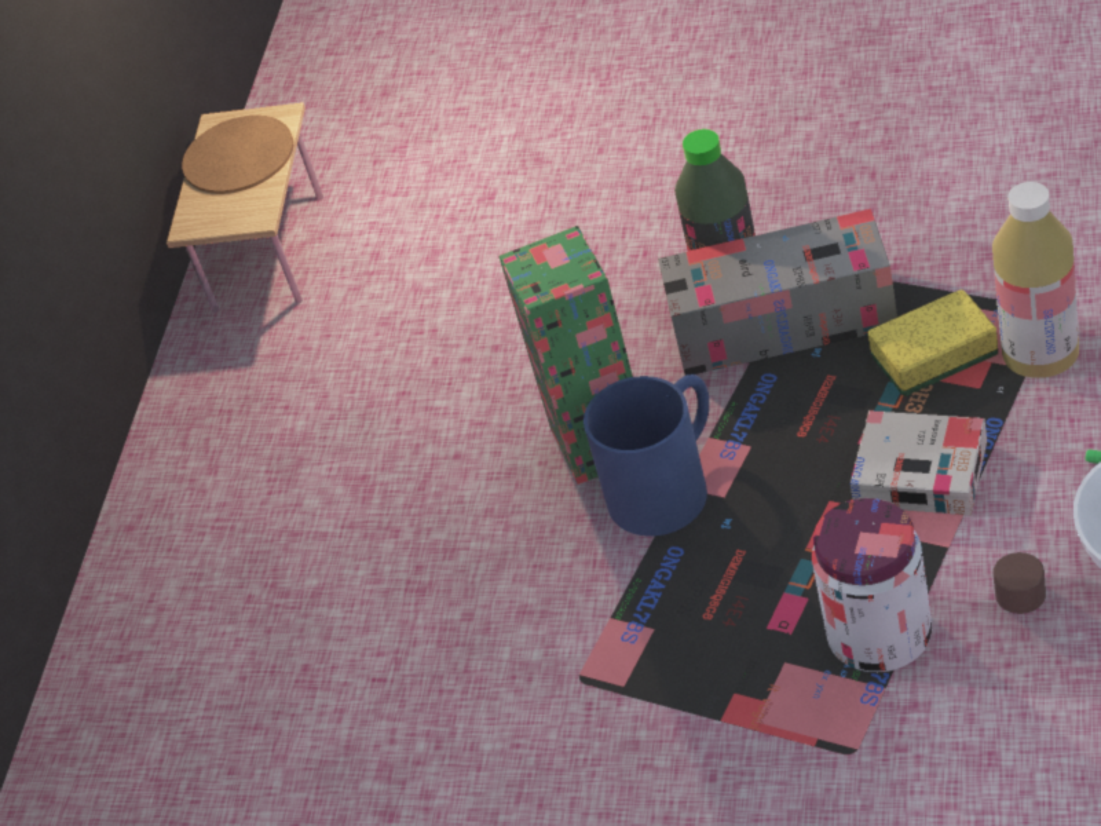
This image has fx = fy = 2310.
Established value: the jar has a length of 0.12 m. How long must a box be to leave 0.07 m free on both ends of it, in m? 0.26
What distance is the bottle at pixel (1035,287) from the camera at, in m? 1.65
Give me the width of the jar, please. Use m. 0.07
